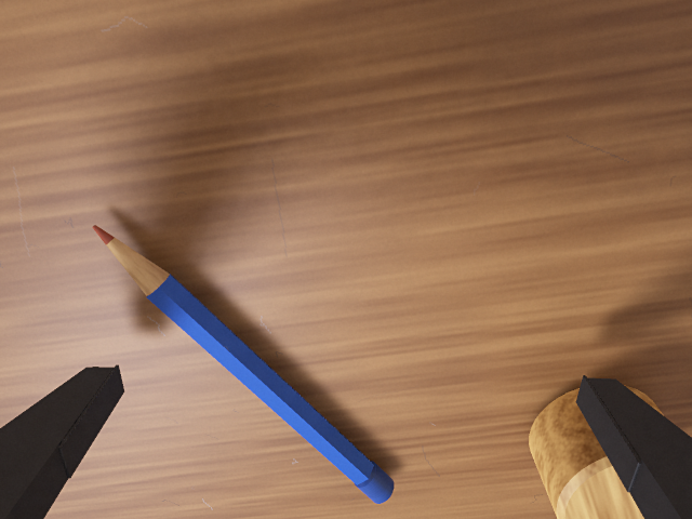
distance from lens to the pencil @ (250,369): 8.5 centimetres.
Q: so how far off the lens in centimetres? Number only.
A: 8.5
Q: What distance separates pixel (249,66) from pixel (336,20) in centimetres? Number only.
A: 1.3
